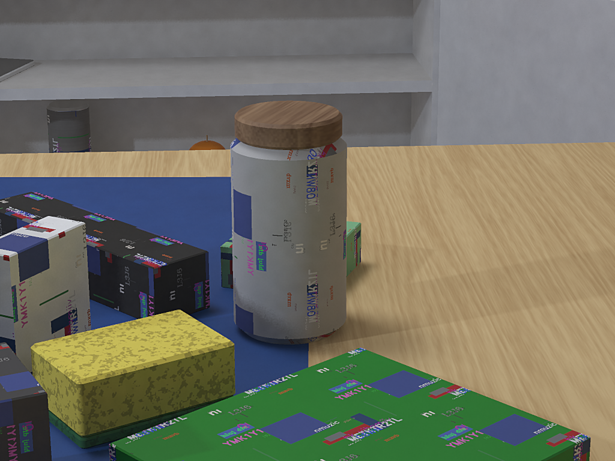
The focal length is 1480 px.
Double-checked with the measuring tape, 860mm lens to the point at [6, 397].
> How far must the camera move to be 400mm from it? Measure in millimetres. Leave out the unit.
460
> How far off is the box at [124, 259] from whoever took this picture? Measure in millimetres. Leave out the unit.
1206
